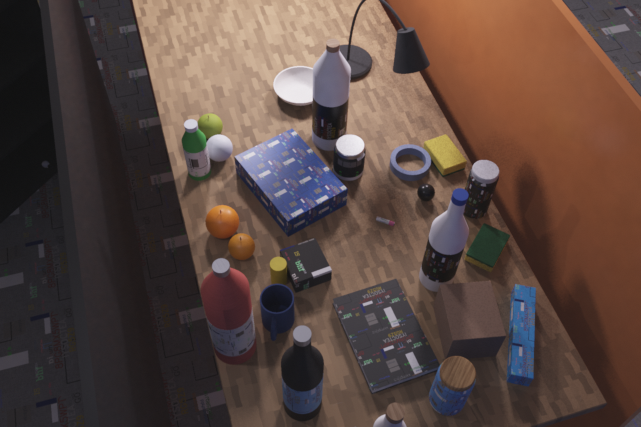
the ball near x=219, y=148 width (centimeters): 6
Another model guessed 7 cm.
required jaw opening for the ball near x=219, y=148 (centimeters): 6
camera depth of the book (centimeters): 144
